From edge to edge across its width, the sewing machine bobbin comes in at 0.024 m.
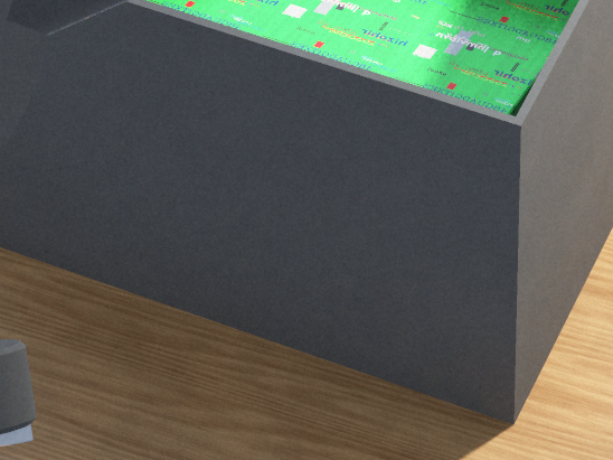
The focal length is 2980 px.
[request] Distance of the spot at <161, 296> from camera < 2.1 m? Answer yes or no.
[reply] Yes.
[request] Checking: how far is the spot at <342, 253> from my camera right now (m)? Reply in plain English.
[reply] The z-distance from the camera to the spot at <342, 253> is 1.4 m.
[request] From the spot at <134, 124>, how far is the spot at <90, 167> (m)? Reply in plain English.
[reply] The 3D distance between the spot at <134, 124> and the spot at <90, 167> comes to 0.05 m.
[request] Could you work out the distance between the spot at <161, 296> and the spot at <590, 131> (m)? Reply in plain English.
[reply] The spot at <161, 296> and the spot at <590, 131> are 0.24 m apart.
